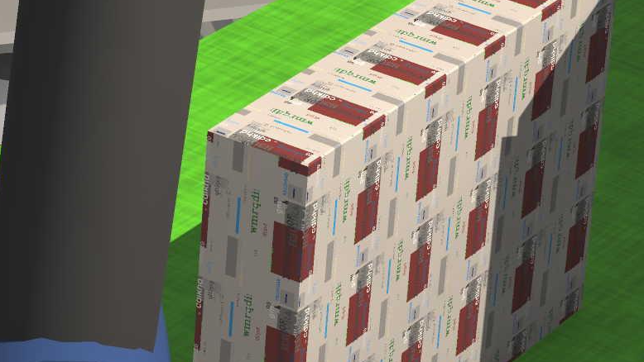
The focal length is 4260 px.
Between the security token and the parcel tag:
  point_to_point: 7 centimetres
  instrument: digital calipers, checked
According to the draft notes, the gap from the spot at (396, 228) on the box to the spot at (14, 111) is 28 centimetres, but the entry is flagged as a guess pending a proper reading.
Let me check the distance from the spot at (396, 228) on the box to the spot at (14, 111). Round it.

About 33 centimetres apart.

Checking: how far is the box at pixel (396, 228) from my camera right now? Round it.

About 193 centimetres.

